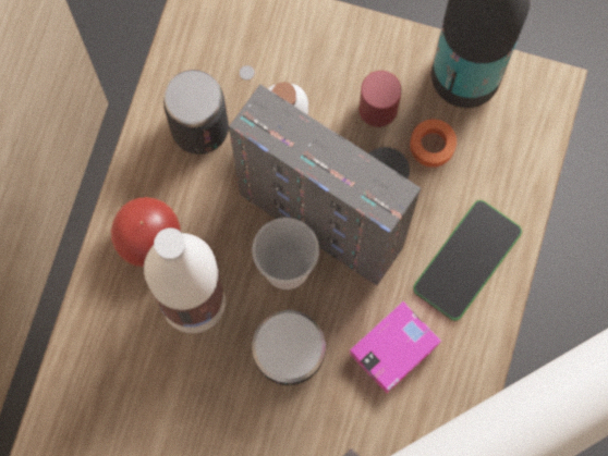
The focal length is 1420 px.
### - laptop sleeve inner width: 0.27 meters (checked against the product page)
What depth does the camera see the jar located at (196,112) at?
Roughly 1.63 meters.

